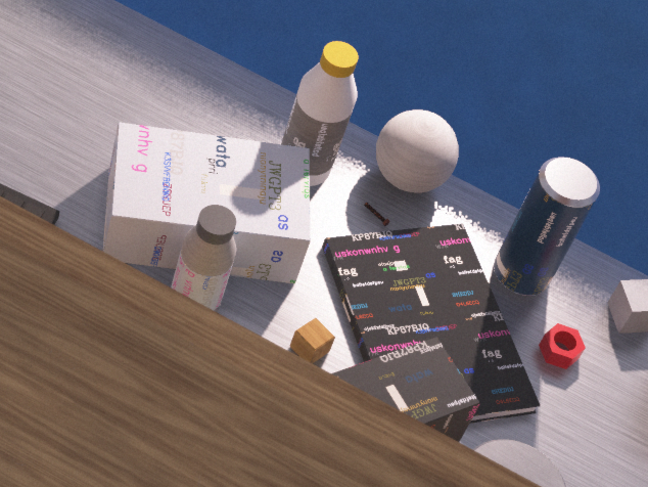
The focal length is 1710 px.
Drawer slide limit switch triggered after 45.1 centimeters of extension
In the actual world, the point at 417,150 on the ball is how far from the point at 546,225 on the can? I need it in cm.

About 14 centimeters

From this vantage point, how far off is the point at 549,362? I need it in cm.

About 146.7 centimeters

